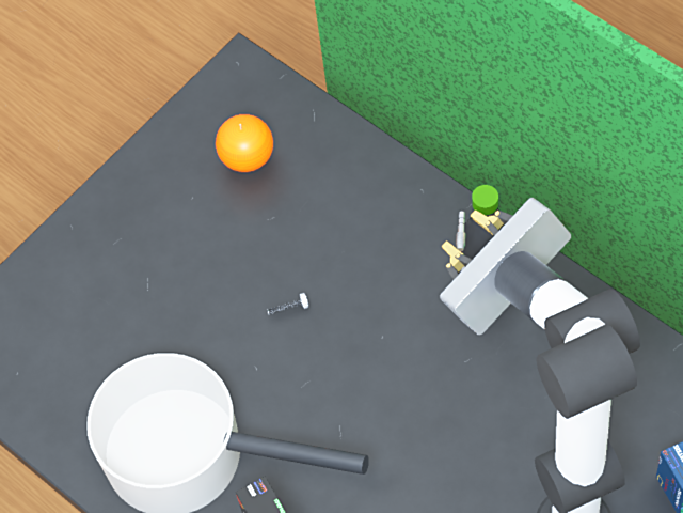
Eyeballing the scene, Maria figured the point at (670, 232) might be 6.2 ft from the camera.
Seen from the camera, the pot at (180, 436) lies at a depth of 7.5 ft.
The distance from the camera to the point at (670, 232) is 8.1 ft.
